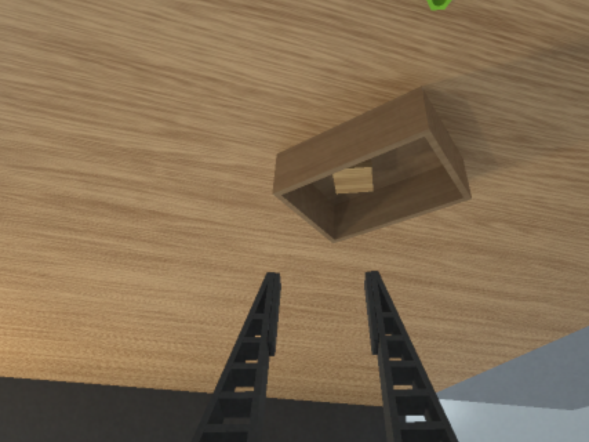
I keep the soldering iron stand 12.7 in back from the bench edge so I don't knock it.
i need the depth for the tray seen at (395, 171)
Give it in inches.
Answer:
Approximately 14 in
